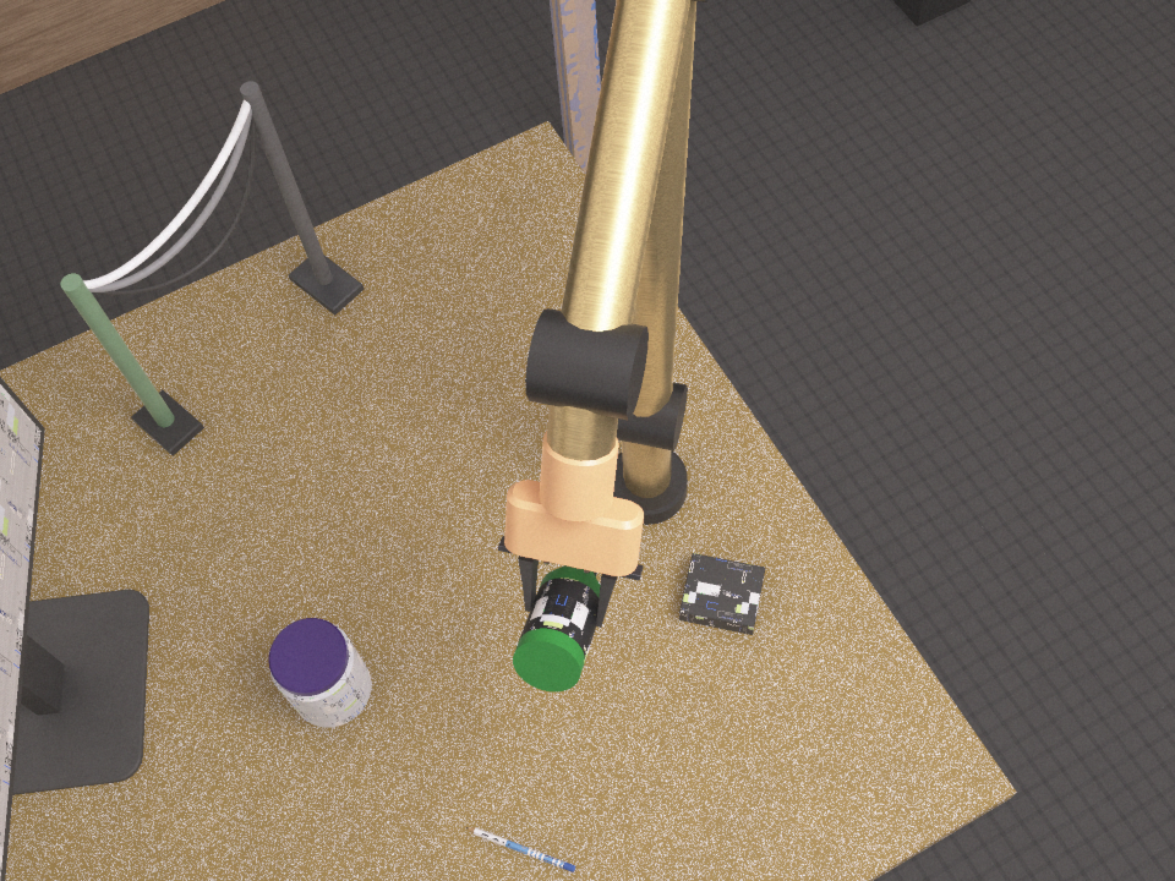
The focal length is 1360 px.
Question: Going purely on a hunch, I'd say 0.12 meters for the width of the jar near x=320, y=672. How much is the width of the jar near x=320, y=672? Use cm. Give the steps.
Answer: Distance ≈ 139.0 cm
Endpoints: (287, 699), (353, 644)
Size in the image = √((353 - 287)² + (699 - 644)²) = 86 px
Actual size = distance × size in the image / focal length = 139.0 × 86 / 1360 = 8.8 cm
